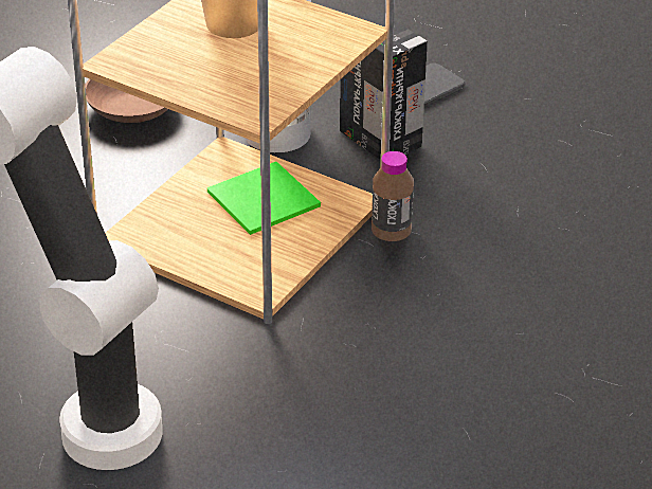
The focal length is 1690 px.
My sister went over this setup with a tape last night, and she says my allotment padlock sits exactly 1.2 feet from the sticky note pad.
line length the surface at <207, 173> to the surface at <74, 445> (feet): 1.7
